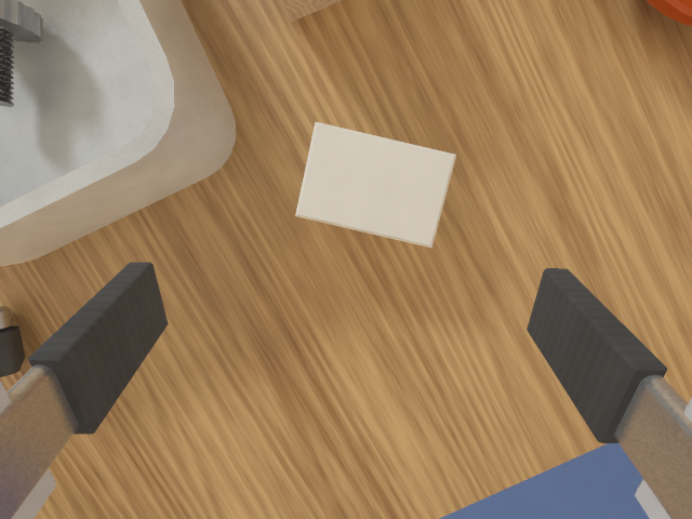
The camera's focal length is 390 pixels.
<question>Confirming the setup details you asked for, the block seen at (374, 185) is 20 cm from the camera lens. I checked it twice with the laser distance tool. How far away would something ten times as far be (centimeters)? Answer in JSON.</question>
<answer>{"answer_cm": 200}</answer>
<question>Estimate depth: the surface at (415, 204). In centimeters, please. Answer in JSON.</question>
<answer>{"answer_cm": 20.1}</answer>
